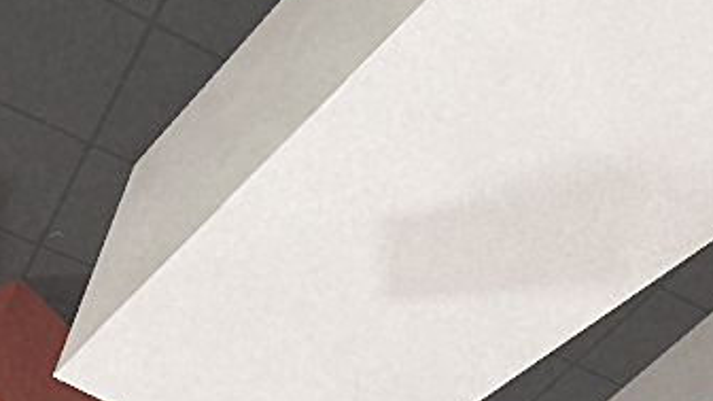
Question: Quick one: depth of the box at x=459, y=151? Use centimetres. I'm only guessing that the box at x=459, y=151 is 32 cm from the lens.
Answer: 14.3

